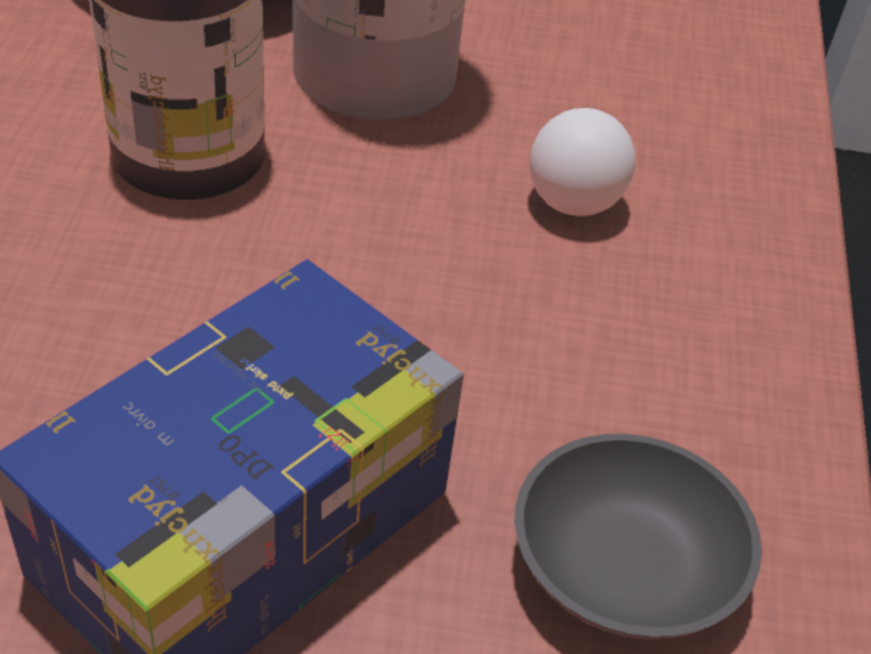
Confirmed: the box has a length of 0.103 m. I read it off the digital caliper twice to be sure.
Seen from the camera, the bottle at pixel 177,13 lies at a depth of 0.342 m.
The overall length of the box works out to 0.103 m.
